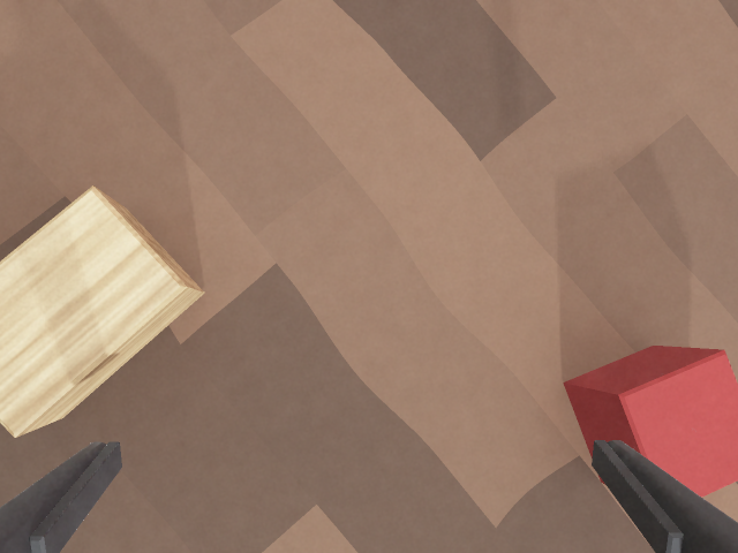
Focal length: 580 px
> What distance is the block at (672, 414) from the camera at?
139 mm
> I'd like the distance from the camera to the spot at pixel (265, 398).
156 mm
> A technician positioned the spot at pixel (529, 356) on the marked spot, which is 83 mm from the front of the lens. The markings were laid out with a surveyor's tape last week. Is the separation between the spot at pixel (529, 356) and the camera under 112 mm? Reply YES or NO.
YES
